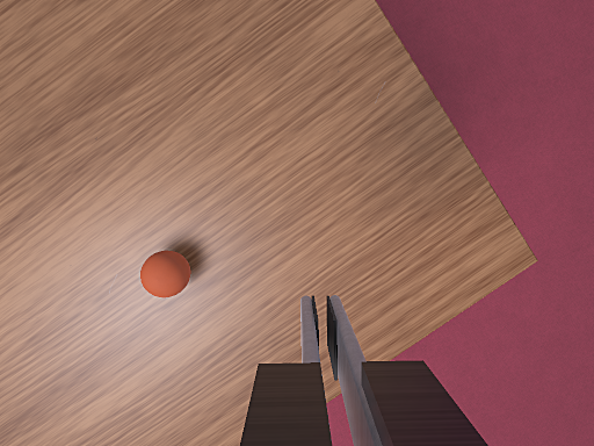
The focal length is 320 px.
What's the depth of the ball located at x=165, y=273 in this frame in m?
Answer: 0.253 meters
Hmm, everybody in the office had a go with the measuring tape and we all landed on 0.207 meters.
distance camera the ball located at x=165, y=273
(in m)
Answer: 0.207 meters
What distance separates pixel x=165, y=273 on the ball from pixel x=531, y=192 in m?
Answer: 1.007 meters
